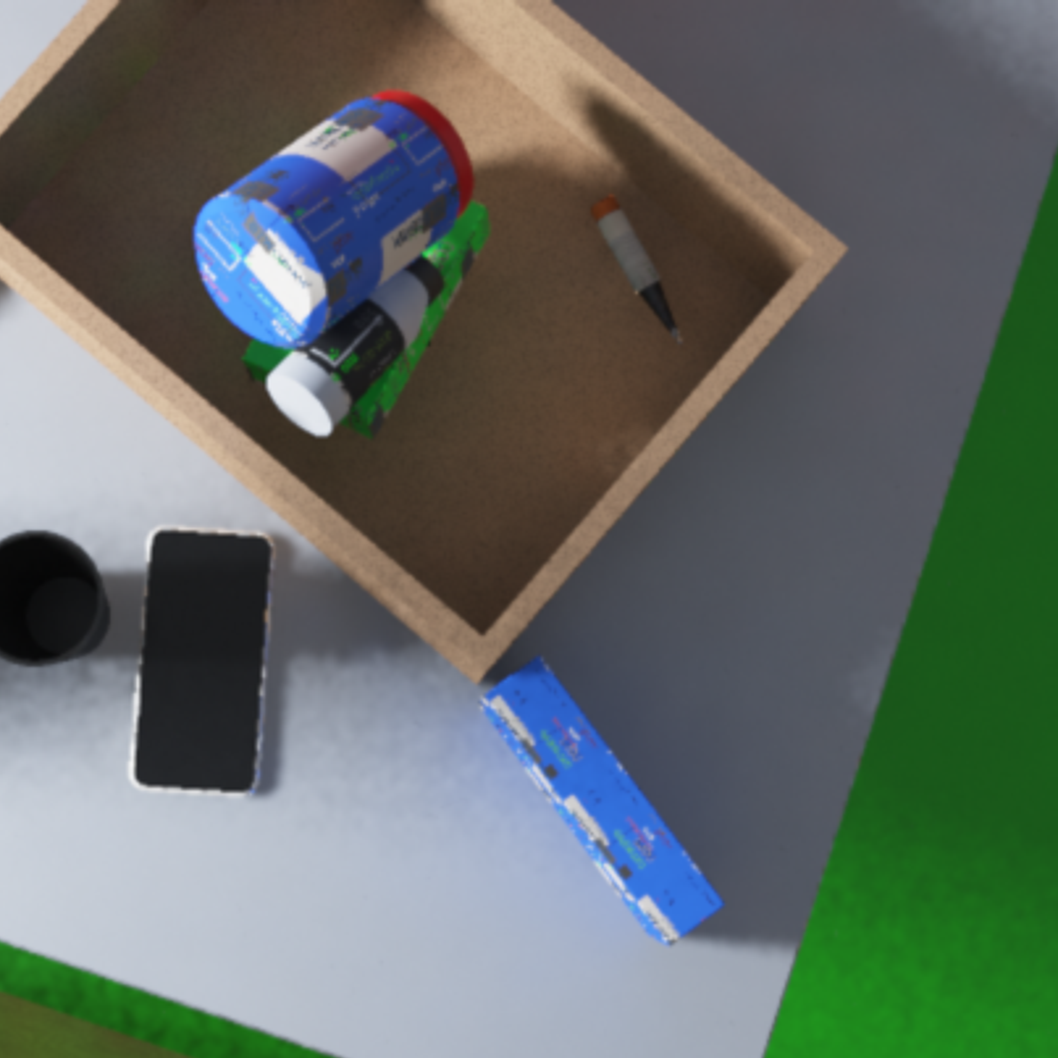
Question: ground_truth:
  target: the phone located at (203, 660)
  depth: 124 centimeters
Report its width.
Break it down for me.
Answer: Depth = 124.0 cm (your figure)
Edges: (140, 656), (266, 665)
Size in pixels = sqrt((266 - 140)^2 + (665 - 656)^2) = 126 px
Focal length: about 2140 px
Real size = depth * size in pixels / focal length = 124.0 * 126 / 2140 = 7.3 cm
